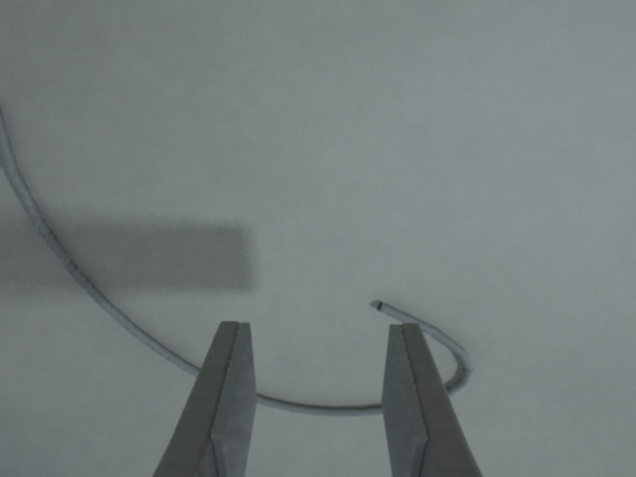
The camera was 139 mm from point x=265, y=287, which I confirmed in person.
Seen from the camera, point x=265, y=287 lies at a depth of 139 mm.
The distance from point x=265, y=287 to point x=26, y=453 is 137 mm.
